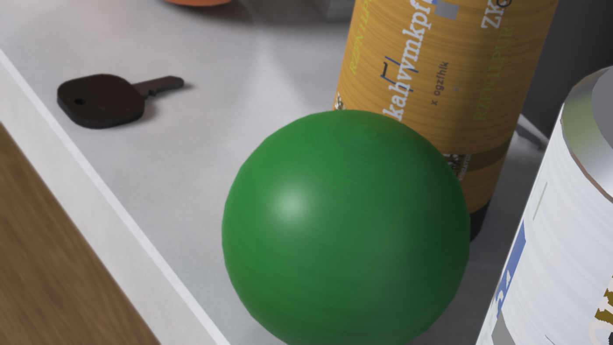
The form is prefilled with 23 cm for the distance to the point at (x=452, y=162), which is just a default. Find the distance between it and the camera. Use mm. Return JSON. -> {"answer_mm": 332}
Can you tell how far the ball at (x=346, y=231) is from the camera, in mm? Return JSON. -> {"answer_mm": 269}
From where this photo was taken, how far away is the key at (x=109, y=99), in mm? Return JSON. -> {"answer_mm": 388}
